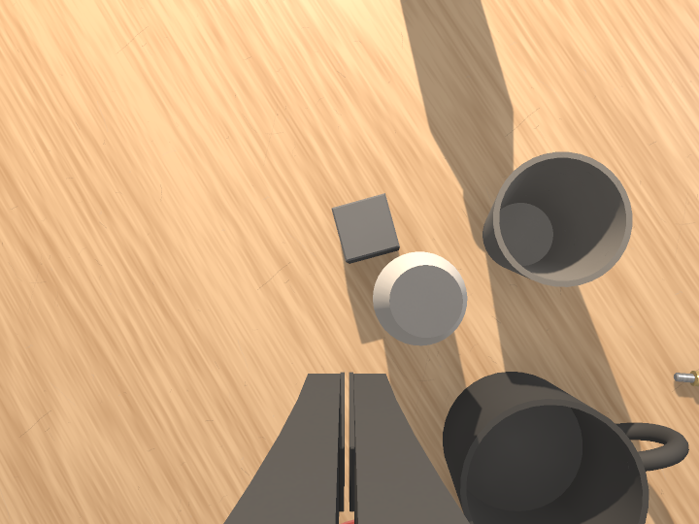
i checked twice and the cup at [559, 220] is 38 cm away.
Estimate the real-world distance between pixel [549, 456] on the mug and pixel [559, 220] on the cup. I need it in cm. 17.5 cm
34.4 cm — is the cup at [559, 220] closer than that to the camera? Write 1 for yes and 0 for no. 0
